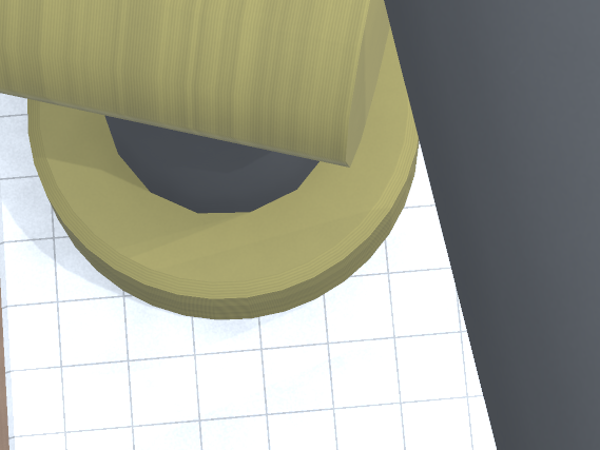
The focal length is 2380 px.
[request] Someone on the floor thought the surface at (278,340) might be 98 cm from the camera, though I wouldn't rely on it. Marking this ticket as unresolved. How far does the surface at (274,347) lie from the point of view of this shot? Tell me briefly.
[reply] Along the camera's viewing axis, the surface at (274,347) is 71.3 cm out.
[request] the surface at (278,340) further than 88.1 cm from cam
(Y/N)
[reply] N
